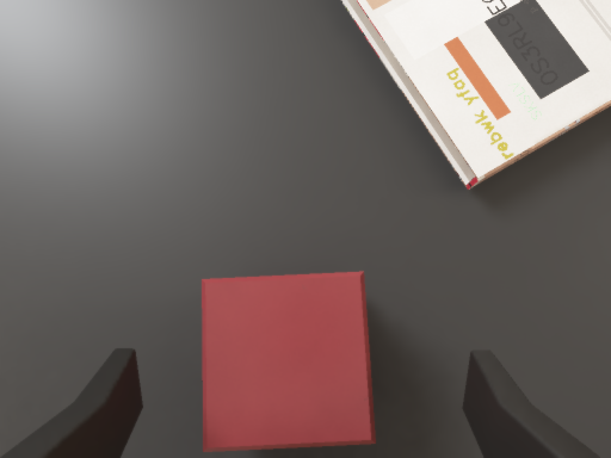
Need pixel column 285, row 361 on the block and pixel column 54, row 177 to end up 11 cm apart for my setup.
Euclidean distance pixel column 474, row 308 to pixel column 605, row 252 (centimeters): 6
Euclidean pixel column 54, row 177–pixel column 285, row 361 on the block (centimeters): 13
